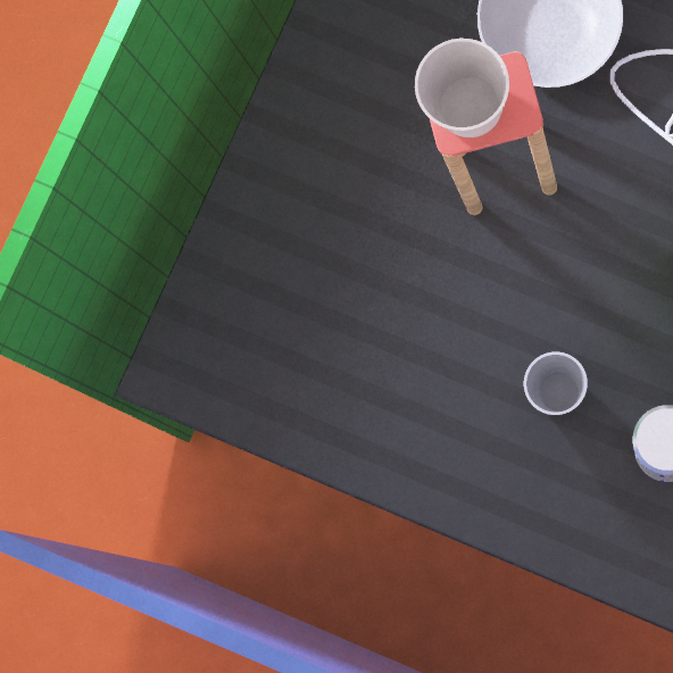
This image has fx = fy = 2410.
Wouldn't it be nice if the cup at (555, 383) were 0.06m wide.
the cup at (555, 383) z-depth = 2.66m
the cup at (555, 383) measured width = 0.07m
